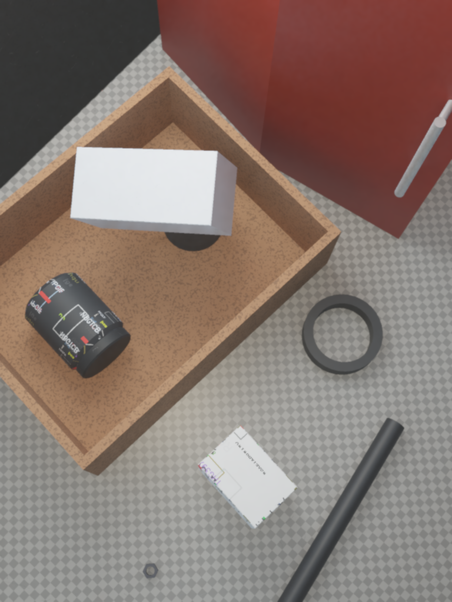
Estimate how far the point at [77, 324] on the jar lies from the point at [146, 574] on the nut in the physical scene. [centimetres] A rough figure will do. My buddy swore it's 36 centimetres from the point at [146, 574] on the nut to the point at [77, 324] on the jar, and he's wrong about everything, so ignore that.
It's about 30 centimetres.
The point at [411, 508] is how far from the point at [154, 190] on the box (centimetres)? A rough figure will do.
Looks like 49 centimetres.
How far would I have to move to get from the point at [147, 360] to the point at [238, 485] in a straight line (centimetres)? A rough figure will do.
21 centimetres
